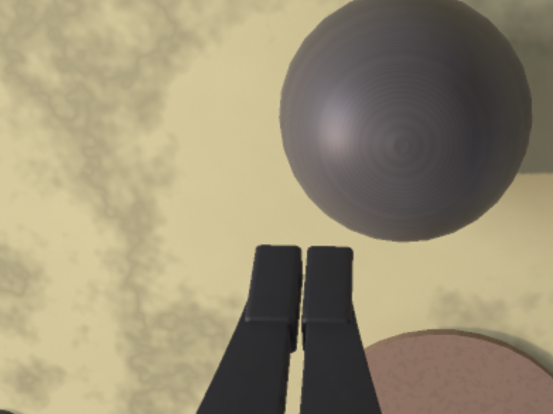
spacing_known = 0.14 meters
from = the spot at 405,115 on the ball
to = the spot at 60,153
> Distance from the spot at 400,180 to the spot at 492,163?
It comes to 0.023 meters.
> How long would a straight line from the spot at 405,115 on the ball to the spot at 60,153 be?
I'll go with the given 0.14 meters.
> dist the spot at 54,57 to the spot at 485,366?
I get 0.18 meters.
